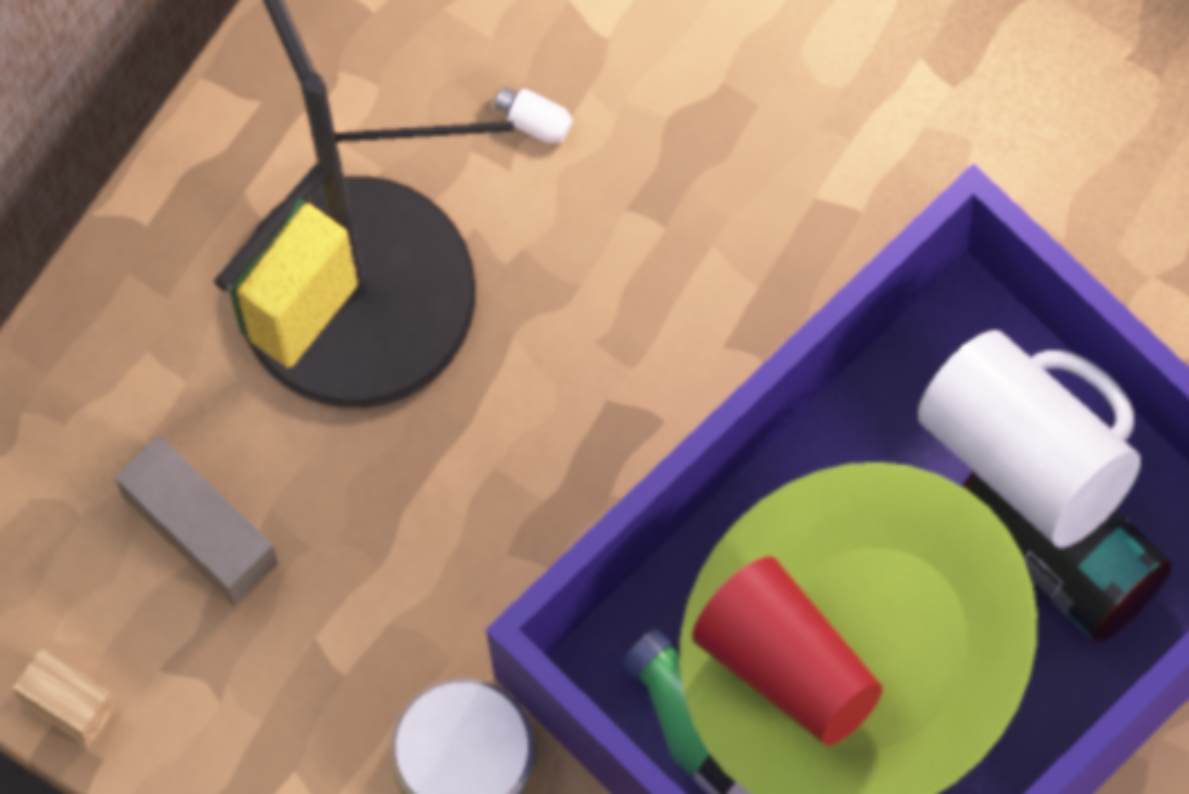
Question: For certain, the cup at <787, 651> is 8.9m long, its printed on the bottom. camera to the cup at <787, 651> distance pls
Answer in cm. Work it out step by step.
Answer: 8.9m can't be right, so I'll go by the picture.
True size ≈ 11.2 cm
Endpoints: (718, 588), (870, 709)
Apparent size = √((870 - 718)² + (709 - 588)²) = 194 px
Focal length ≈ 6460 px
Depth = focal length · true size / apparent size = 6460 · 11.2 / 194 = 372.9 cm
